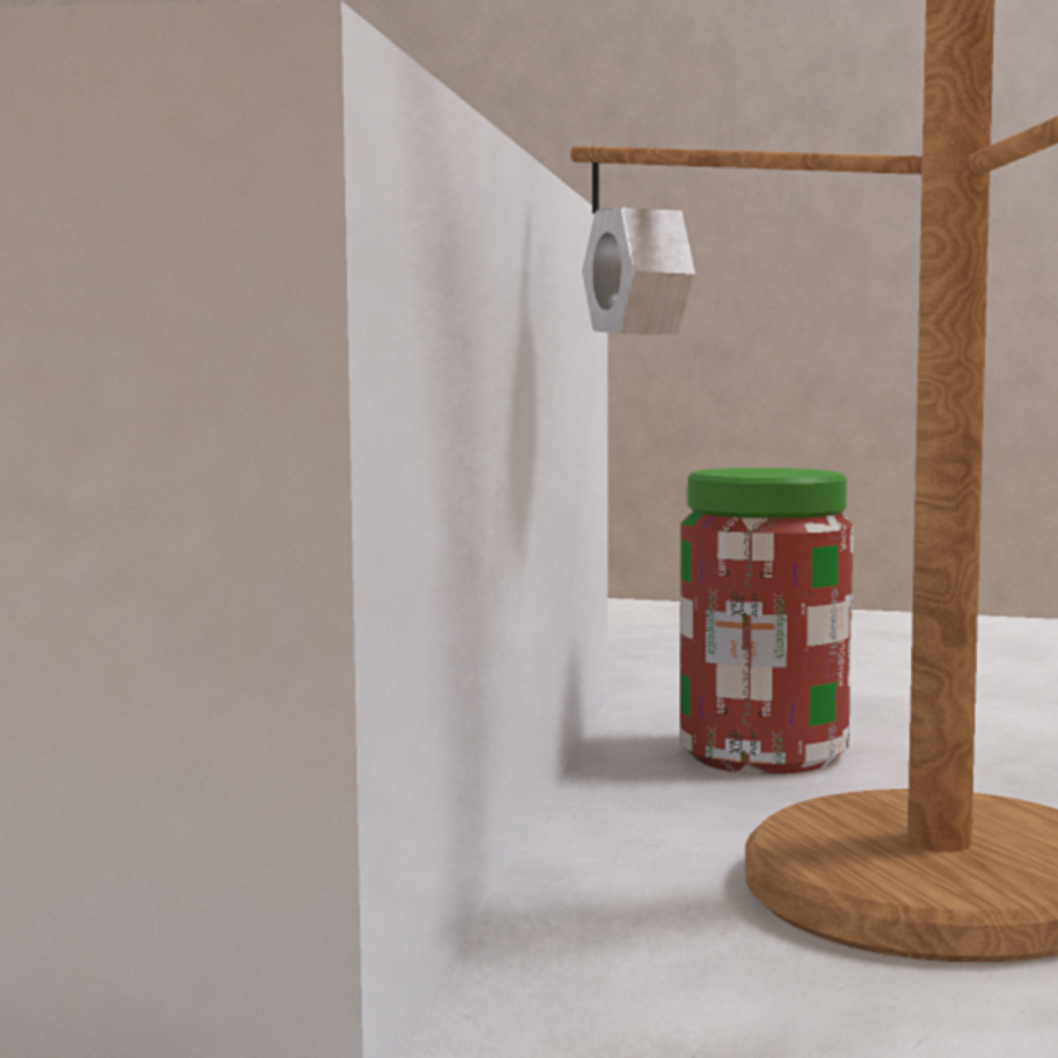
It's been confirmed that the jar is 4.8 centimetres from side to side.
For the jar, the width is 4.8 centimetres.
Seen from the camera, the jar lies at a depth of 39.3 centimetres.
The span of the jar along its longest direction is 8.5 centimetres.
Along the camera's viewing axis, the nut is 32.3 centimetres out.
